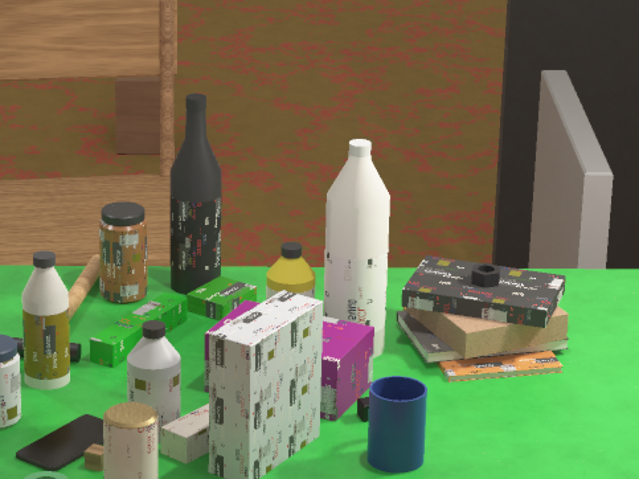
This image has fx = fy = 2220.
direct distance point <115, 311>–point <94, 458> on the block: 49 centimeters
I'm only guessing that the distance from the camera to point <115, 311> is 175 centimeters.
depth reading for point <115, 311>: 327 centimeters
